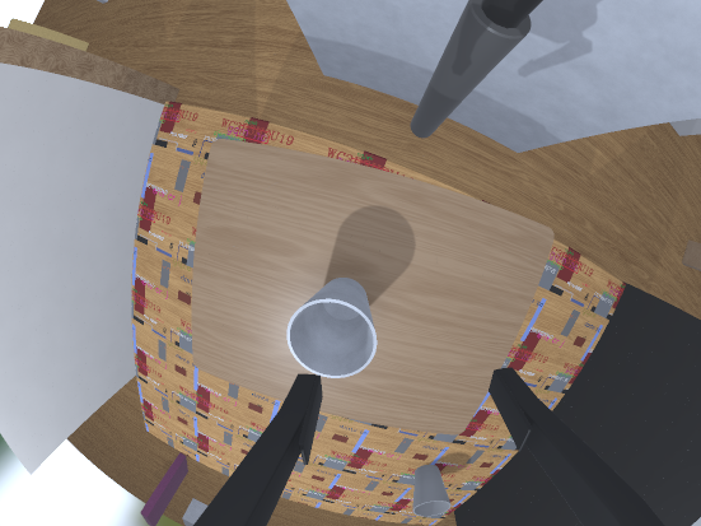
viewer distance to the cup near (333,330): 13 in
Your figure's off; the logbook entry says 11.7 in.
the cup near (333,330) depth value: 11.7 in
